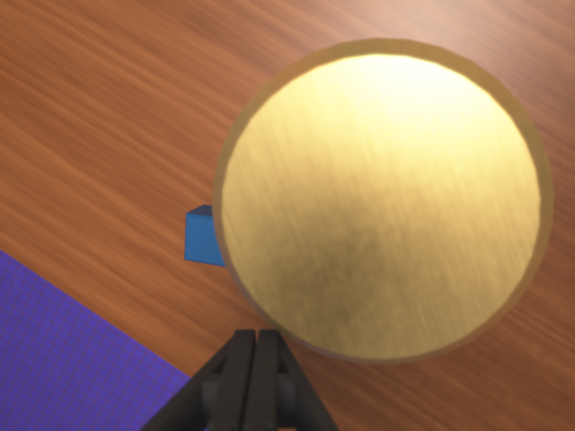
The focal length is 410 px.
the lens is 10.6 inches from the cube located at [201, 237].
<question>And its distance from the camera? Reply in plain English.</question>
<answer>Seen from the camera, the cube located at [201, 237] lies at a depth of 10.6 inches.</answer>
